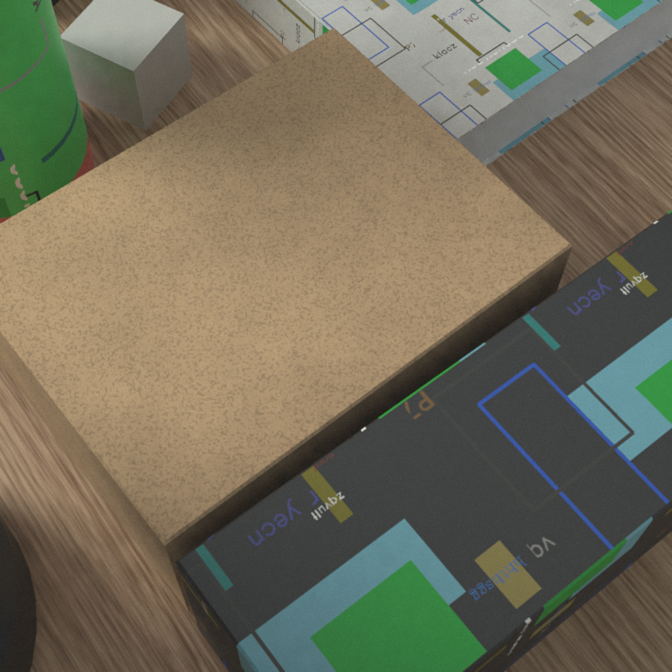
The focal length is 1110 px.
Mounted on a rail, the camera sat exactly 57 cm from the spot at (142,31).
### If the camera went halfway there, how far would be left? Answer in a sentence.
Going by the figure you gave, it's 28.5 cm.

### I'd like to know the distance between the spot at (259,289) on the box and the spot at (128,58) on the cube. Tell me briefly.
18.4 cm

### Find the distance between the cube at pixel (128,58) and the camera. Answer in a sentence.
The camera is 56.1 cm from the cube at pixel (128,58).

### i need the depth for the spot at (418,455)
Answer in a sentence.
The depth is 40.5 cm.

